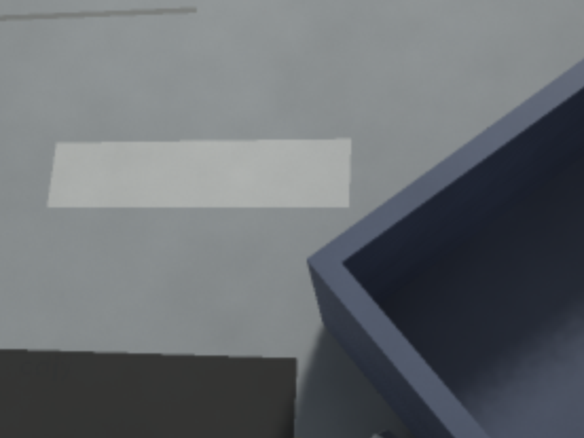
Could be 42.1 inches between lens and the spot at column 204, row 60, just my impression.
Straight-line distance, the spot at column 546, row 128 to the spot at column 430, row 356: 3.2 inches.
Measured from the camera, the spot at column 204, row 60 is 17.4 inches away.
